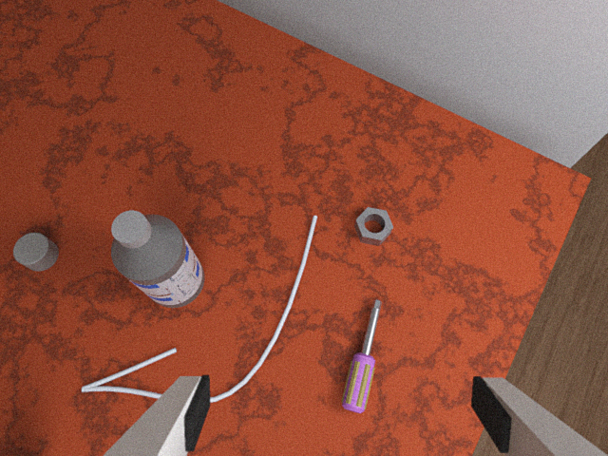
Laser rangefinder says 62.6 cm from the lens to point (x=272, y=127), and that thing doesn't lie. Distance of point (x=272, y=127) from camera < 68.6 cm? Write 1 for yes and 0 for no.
1
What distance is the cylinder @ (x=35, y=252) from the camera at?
Depth: 52.8 cm.
